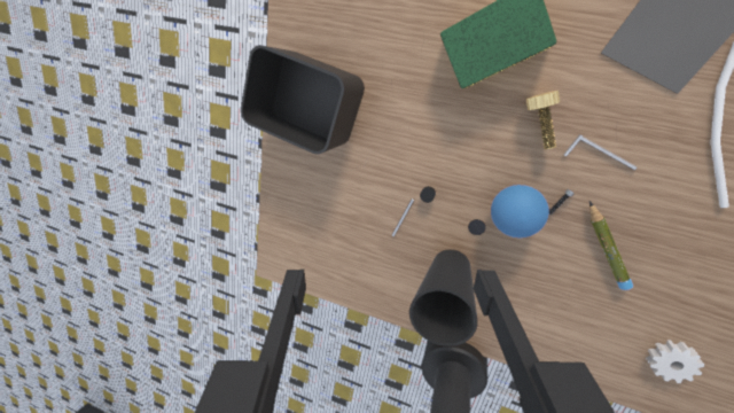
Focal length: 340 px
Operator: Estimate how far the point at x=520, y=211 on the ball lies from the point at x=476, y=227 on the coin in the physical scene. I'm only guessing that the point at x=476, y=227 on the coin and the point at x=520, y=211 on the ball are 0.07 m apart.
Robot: Approximately 0.08 m.
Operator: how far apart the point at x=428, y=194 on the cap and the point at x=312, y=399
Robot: Approximately 1.68 m.
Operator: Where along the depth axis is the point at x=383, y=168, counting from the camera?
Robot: Approximately 0.42 m.
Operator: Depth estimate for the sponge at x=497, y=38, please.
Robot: Approximately 0.31 m.
